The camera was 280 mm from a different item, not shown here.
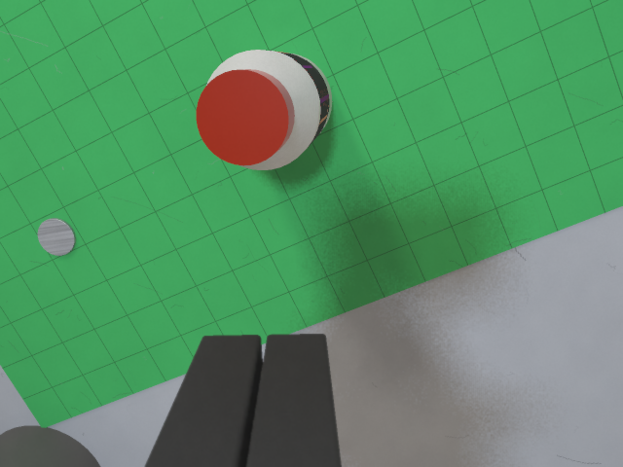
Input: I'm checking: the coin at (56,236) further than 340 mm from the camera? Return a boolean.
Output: false
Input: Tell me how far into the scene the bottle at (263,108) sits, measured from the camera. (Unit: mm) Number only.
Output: 176
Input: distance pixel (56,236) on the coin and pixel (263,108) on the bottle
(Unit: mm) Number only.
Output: 172
